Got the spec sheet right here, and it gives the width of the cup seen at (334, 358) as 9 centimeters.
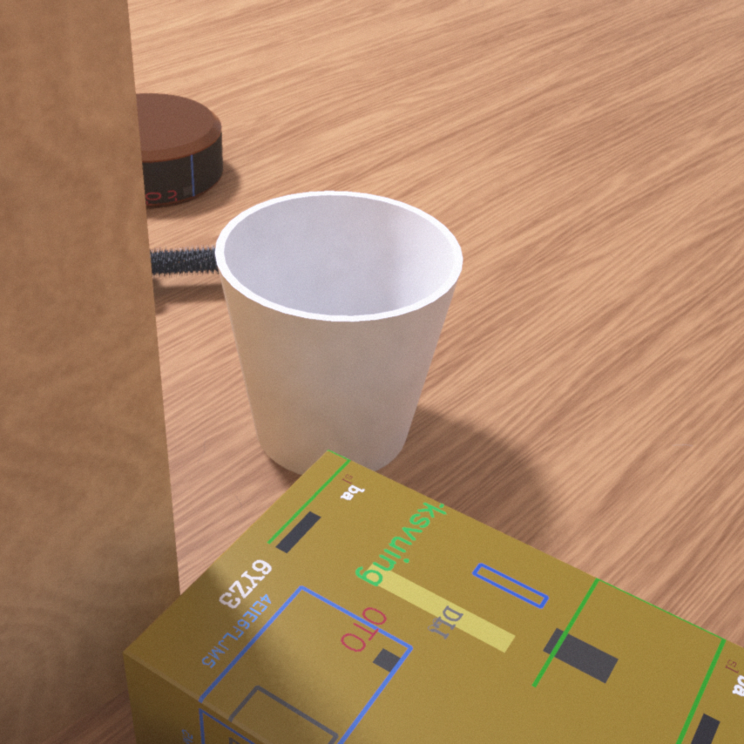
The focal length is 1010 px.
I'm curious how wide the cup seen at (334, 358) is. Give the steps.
Actual span = 9.0 cm, as given
No estimate is needed, so the answer is 9.0 cm.
